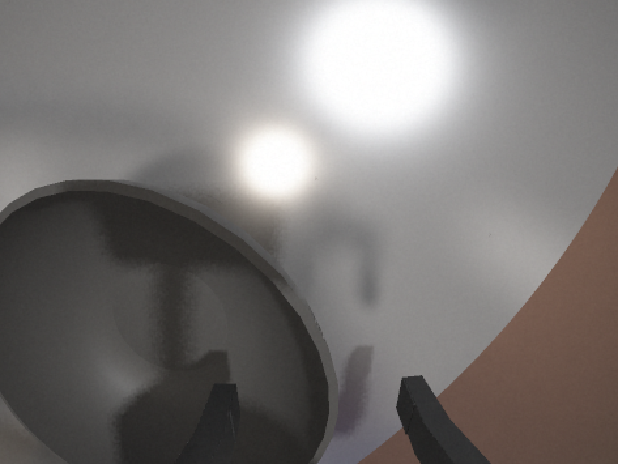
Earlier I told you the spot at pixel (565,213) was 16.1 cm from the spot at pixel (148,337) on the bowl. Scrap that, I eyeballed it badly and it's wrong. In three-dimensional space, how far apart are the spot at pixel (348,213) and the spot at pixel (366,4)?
~8.9 cm
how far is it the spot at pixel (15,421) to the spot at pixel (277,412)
~24.3 cm
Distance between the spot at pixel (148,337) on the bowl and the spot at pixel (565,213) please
~22.2 cm
